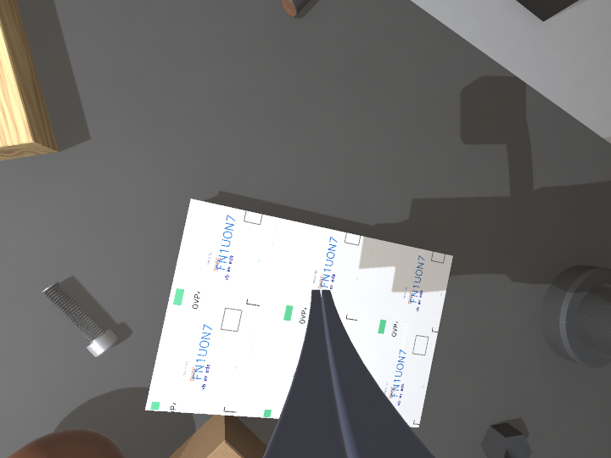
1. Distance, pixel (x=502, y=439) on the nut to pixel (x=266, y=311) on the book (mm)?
233 mm
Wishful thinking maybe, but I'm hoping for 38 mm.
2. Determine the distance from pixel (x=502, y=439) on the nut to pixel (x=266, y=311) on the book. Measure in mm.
233 mm
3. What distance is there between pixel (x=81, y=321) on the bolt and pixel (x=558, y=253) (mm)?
382 mm
